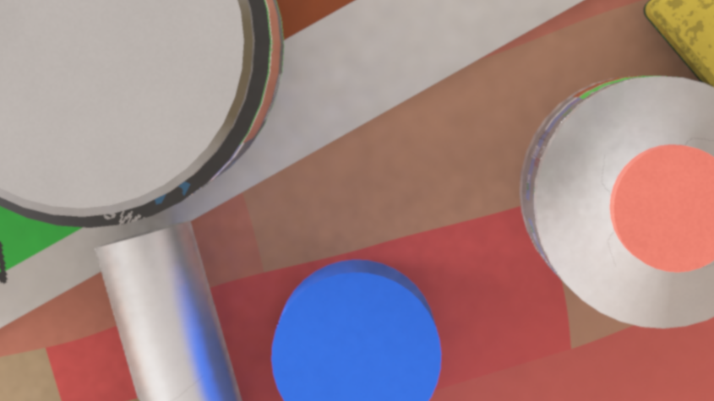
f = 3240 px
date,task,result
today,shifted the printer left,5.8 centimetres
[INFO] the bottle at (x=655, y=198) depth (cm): 76.3
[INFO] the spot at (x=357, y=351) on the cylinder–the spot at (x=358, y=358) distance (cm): 0.2
